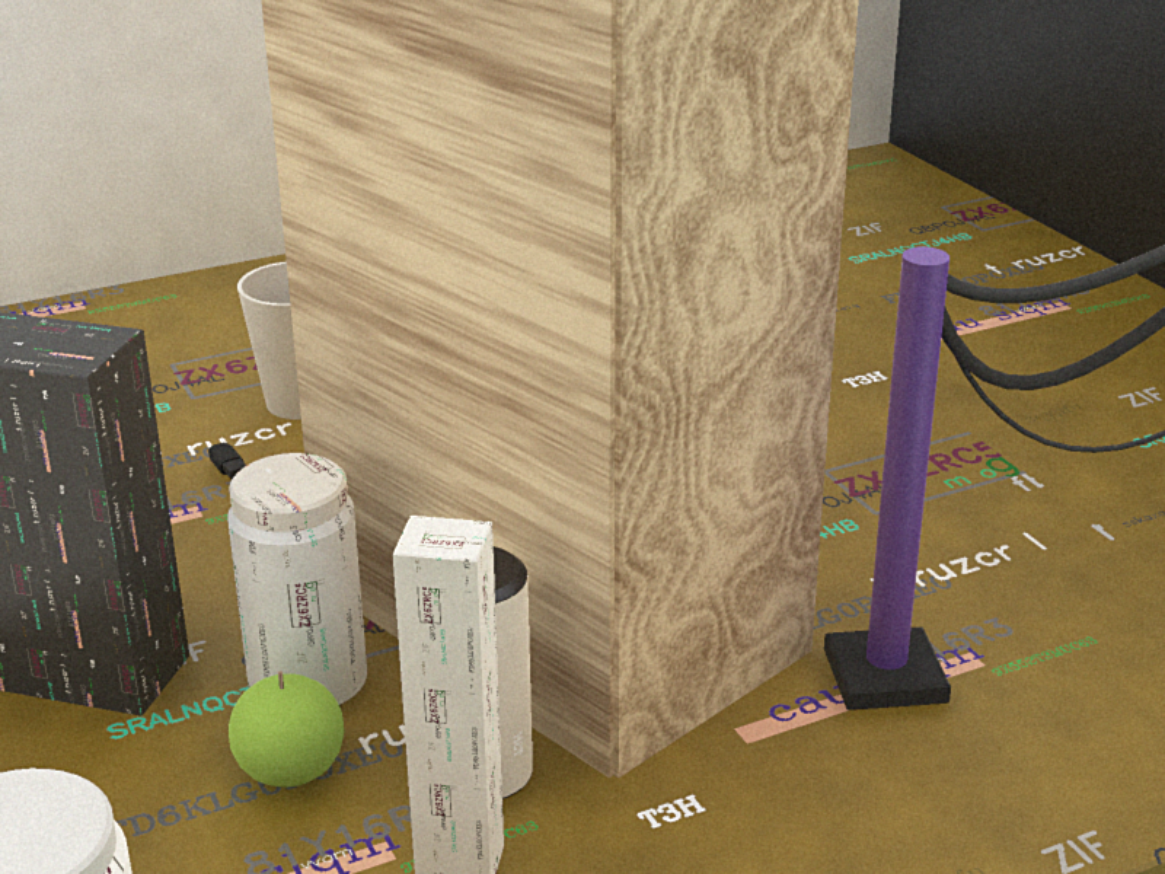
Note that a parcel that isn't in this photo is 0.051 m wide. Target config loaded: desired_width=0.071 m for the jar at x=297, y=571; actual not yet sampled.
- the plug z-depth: 1.226 m
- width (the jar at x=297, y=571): 0.067 m
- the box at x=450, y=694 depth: 0.815 m
